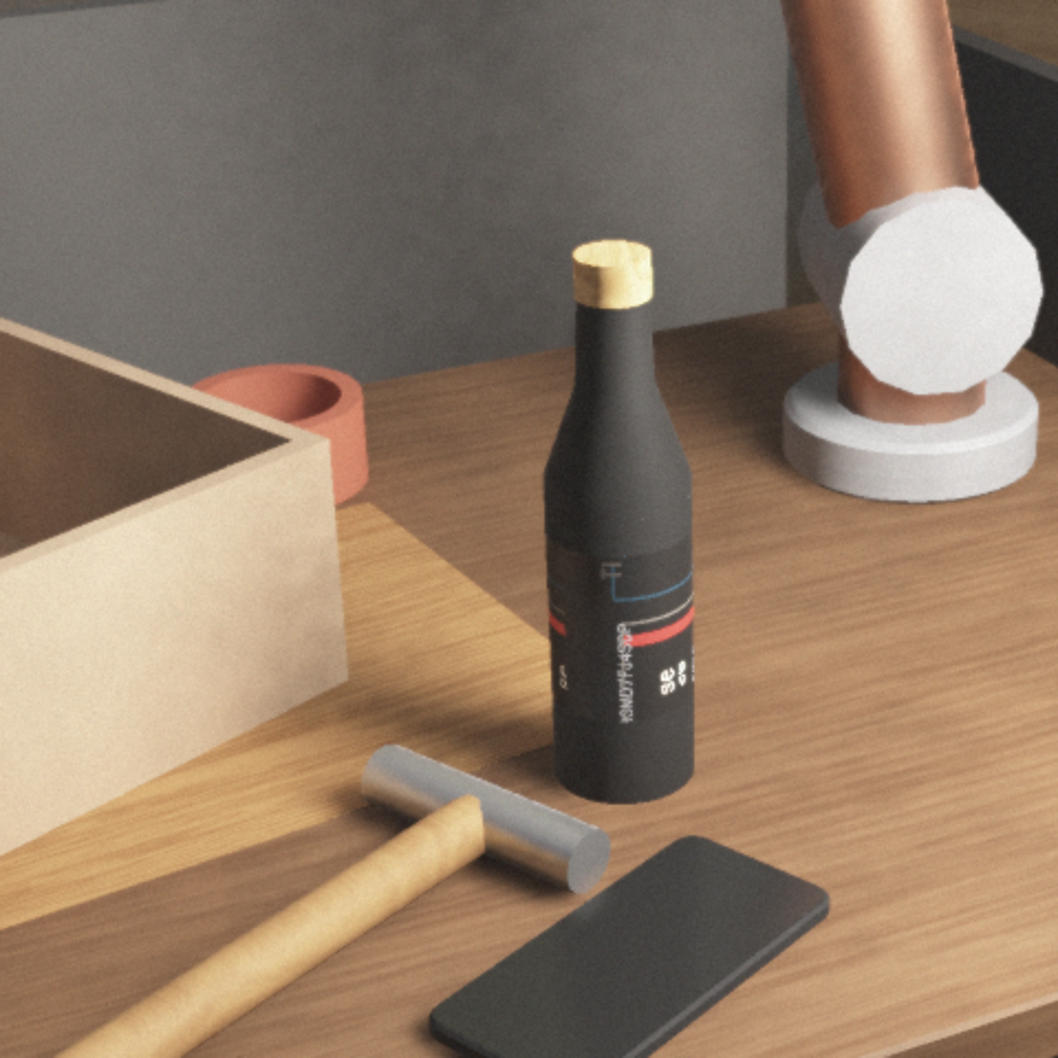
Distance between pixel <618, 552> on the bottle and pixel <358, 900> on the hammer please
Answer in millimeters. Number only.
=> 169
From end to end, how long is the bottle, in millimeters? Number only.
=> 235
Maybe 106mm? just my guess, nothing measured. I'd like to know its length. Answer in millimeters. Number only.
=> 235
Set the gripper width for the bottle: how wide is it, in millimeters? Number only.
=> 58
